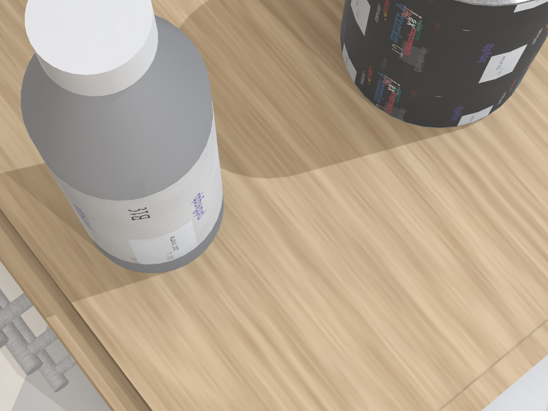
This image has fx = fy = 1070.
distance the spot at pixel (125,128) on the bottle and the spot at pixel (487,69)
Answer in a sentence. Measured point to point, the spot at pixel (125,128) on the bottle and the spot at pixel (487,69) are 14 centimetres apart.
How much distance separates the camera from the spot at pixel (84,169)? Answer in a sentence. Relative to the camera, the spot at pixel (84,169) sits at a depth of 28.5 centimetres.
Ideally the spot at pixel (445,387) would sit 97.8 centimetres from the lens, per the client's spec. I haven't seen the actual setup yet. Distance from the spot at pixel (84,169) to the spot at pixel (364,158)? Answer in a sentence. The Euclidean distance from the spot at pixel (364,158) to the spot at pixel (84,169) measures 14.9 centimetres.
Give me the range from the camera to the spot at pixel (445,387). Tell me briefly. The spot at pixel (445,387) sits 38.3 centimetres from the camera.
